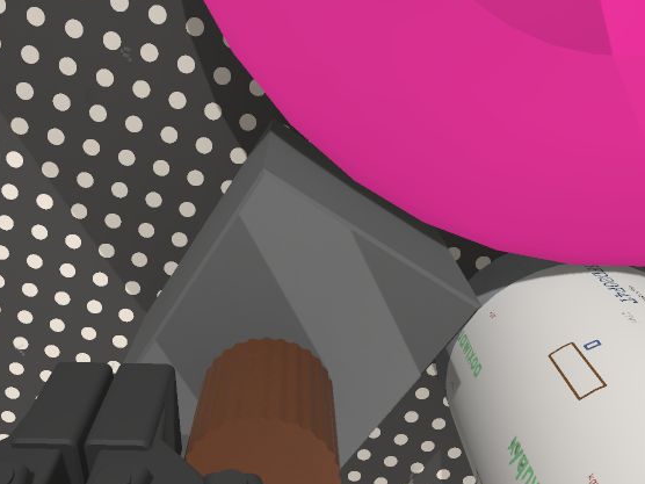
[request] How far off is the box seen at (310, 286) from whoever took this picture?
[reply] 11.9 centimetres
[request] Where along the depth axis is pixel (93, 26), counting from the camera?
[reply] 14.5 centimetres
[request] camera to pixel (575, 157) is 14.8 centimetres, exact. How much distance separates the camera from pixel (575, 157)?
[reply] 14.8 centimetres
